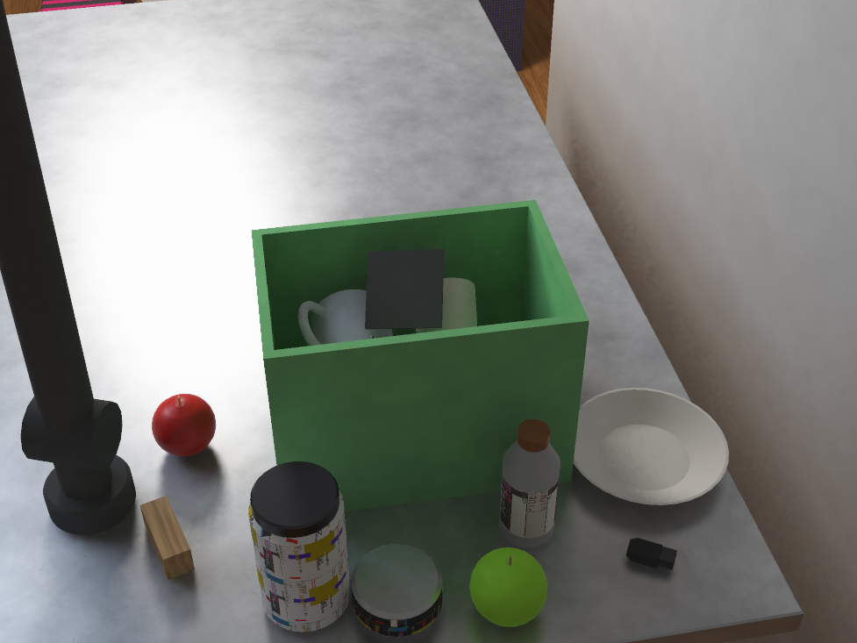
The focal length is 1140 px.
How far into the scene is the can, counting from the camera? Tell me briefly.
About 104.6 cm.

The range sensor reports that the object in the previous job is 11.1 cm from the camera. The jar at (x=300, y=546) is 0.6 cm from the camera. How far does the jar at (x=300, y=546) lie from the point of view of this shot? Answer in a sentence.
I think there's been a mix-up: it looks like 97.1 cm, not 0.6 cm.

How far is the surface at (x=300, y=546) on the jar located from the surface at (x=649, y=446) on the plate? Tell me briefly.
Around 43.4 cm.

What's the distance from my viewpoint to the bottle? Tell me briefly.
Somewhere near 106.9 cm.

